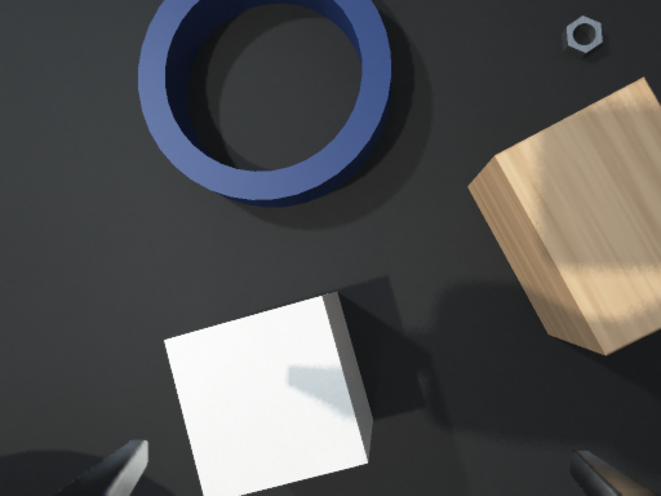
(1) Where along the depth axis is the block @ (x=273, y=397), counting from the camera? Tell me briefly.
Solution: Its depth is about 17.9cm.
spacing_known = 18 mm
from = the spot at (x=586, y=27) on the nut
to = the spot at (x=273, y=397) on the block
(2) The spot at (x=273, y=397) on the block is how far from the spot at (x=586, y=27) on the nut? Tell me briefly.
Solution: About 18.4cm, going by the photo. Is 18 mm a typo?
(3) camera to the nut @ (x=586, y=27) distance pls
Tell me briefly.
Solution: Roughly 22.3cm.
